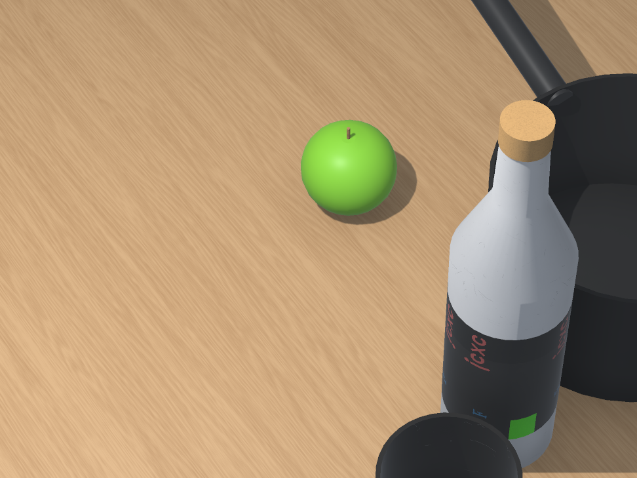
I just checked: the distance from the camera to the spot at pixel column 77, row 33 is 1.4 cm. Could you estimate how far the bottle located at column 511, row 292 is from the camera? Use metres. around 1.025 metres
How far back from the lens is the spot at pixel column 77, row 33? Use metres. About 1.436 metres, going by the photo. Is 1.4 cm a typo?
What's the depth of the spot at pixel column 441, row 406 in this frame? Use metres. around 1.177 metres
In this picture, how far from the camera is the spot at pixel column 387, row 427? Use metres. around 1.198 metres
